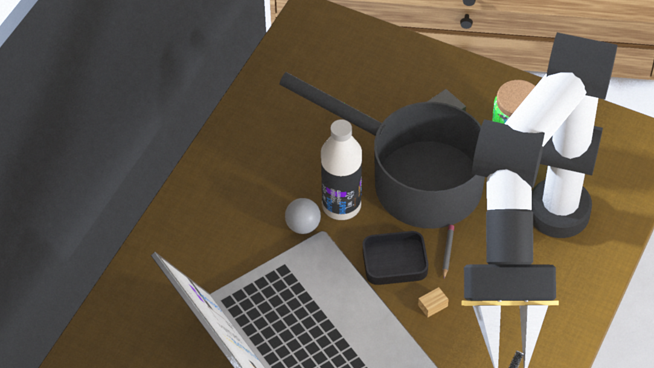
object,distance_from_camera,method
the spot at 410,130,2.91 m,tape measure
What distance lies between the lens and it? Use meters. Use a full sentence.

The camera sees the spot at 410,130 at a depth of 2.91 m.

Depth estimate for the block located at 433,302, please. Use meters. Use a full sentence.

The block located at 433,302 is at a depth of 2.72 m.

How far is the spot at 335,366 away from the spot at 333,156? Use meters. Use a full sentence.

A straight line from the spot at 335,366 to the spot at 333,156 would be 0.34 m long.

